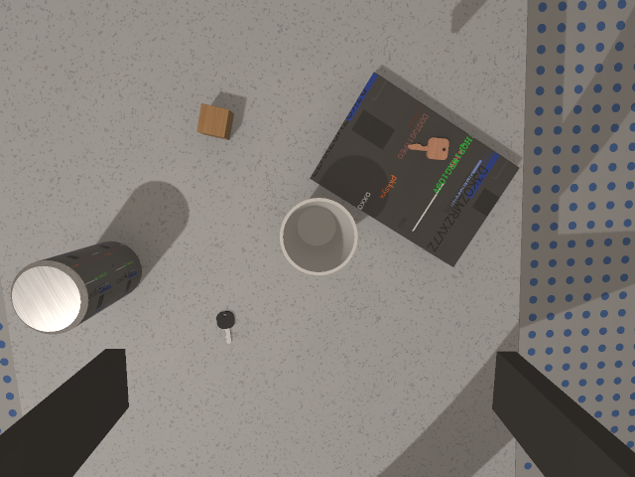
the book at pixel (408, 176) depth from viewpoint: 43.5 cm
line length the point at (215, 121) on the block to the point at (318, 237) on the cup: 16.7 cm
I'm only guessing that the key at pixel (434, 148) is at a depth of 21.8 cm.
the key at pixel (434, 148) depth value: 42.8 cm
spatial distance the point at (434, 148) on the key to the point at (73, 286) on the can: 37 cm
